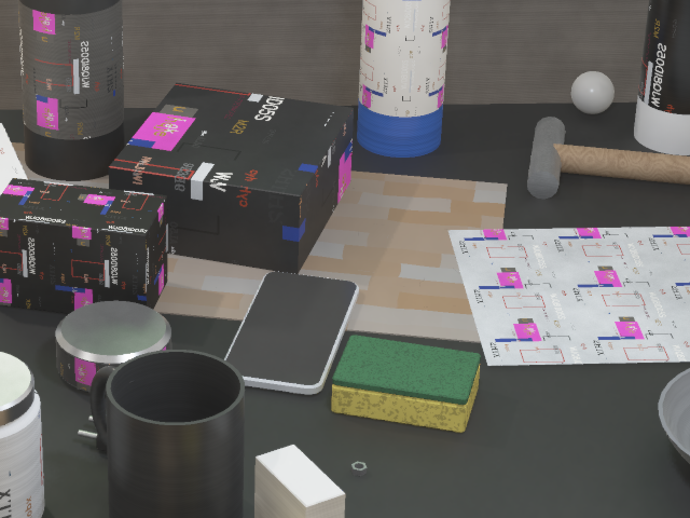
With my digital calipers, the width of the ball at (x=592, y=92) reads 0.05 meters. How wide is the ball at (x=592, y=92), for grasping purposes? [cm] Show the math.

Real size = 5.0 cm (given)
So the width is 5.0 cm.
